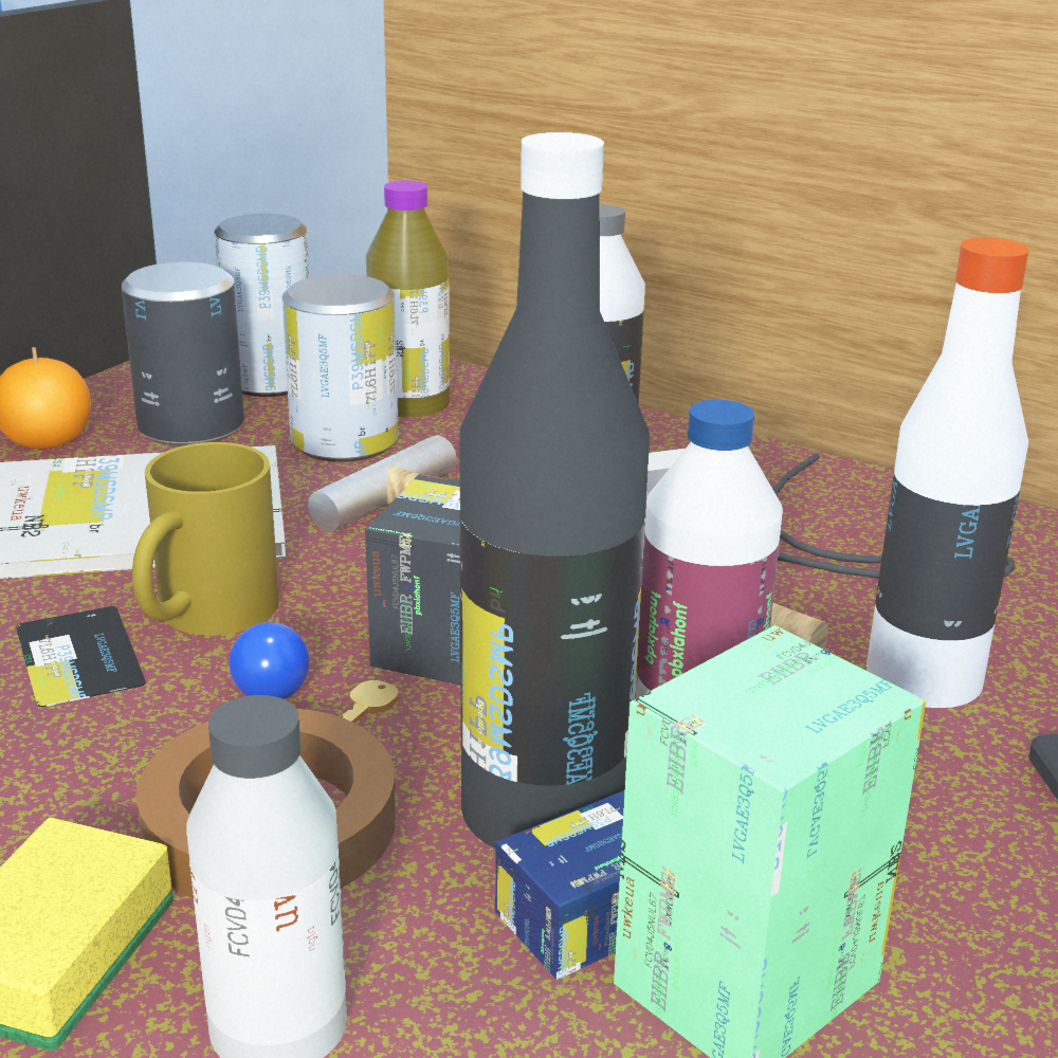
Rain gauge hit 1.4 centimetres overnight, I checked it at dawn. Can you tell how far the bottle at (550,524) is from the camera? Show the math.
Physical span ≈ 7.3 cm
Endpoints: (460, 491), (646, 490)
Span in pixels = √((646 - 460)² + (491 - 490)²) = 186 px
Focal length ≈ 1500 px
Depth = focal length · physical span / span in pixels = 1500 · 7.3 / 186 = 58.9 cm
